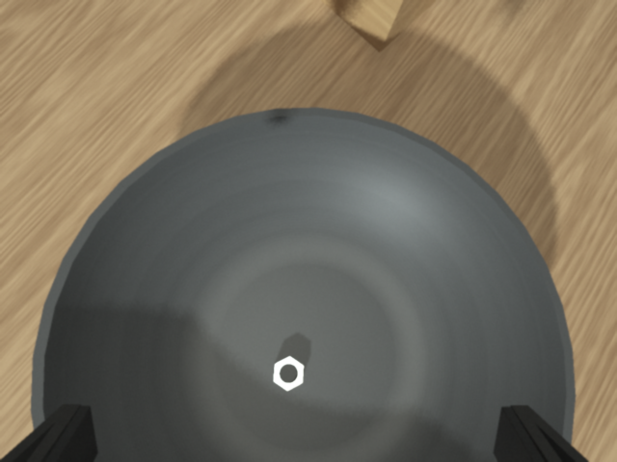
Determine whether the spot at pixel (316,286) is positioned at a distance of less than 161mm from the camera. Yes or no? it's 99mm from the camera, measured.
Yes.
